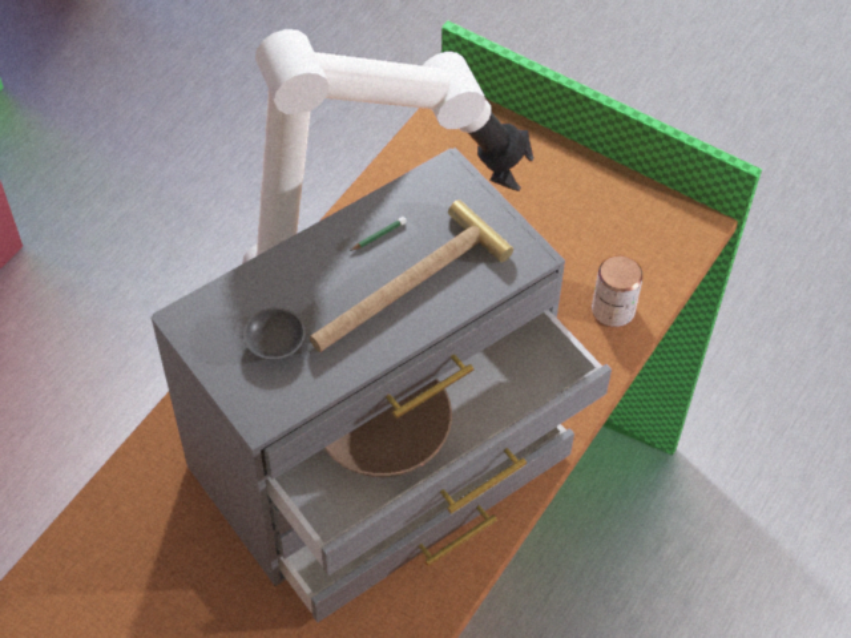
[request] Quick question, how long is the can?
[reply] about 0.4 feet
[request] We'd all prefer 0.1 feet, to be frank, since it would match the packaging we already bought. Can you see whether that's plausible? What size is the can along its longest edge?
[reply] about 0.4 feet
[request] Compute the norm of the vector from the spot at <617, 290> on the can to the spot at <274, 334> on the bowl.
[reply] about 2.2 feet
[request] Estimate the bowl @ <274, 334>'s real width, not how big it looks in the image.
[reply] about 0.3 feet
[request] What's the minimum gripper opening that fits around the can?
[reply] about 0.2 feet
